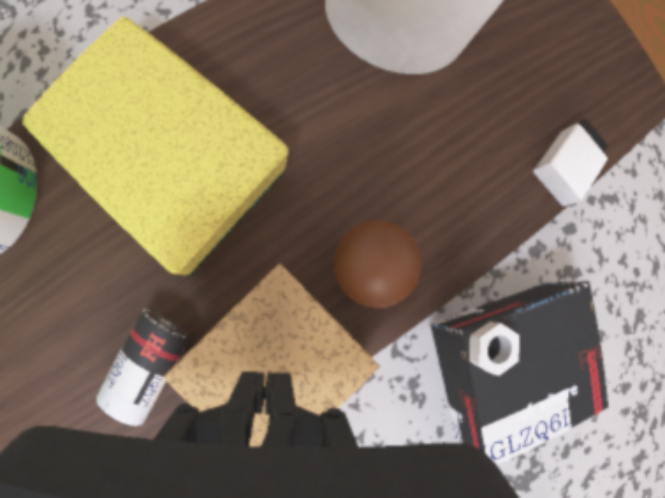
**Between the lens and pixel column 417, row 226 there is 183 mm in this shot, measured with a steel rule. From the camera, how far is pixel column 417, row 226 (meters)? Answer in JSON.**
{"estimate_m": 0.183}

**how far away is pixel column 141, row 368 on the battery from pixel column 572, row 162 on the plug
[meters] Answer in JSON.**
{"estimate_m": 0.197}

